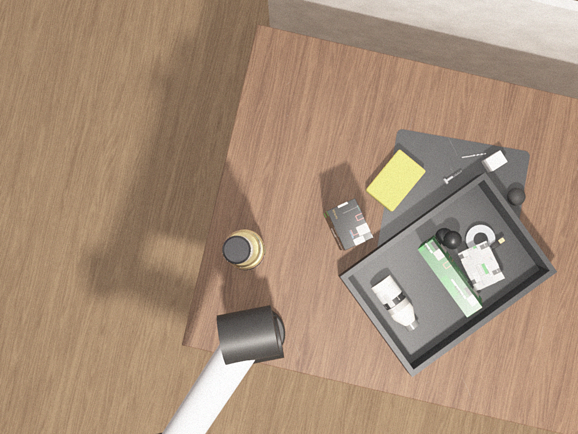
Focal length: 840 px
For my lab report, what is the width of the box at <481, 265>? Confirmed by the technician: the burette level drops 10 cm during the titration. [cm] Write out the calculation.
Distance from the camera ≈ 180.7 cm
Edge pixels: (466, 273), (495, 259)
Size in pixels = √((495 − 466)² + (273 − 259)²) = 32 px
Real size = distance from the camera × size in pixels ÷ focal length = 180.7 × 32 ÷ 840 = 6.9 cm
